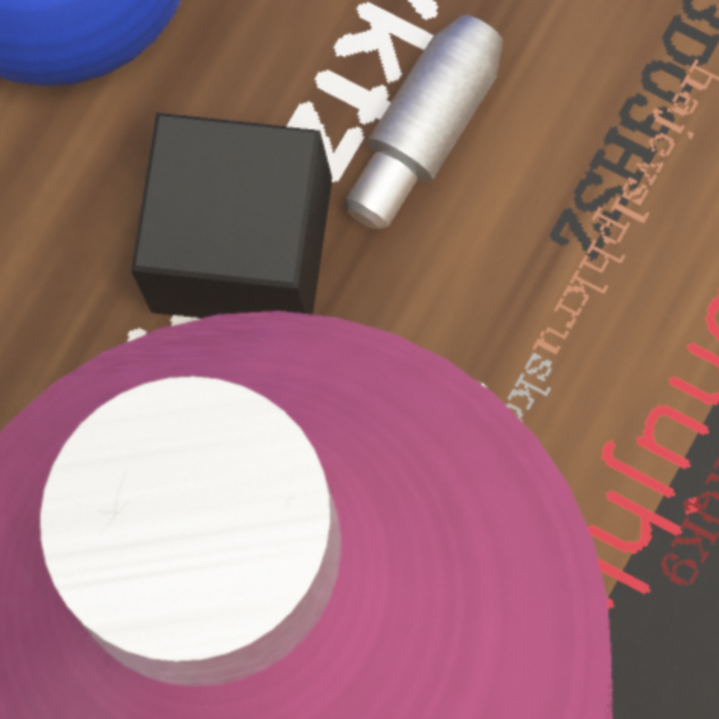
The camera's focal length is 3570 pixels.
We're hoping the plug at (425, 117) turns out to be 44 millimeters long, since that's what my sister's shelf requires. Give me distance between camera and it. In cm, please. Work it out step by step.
True span ≈ 4.7 cm
Edges: (360, 222), (484, 24)
Span in pixels = sqrt((484 - 360)^2 + (222 - 24)^2) = 234 px
Distance = focal length * true span / span in pixels = 3570 * 4.7 / 234 = 71.7 cm
